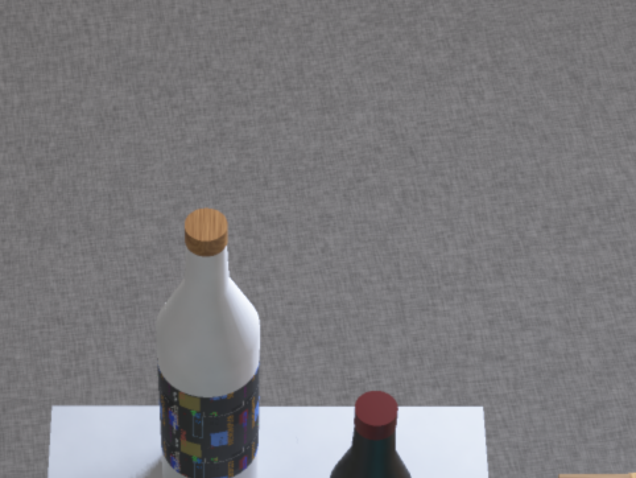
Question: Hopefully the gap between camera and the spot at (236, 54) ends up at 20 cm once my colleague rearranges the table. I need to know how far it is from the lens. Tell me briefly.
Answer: Around 342 cm.

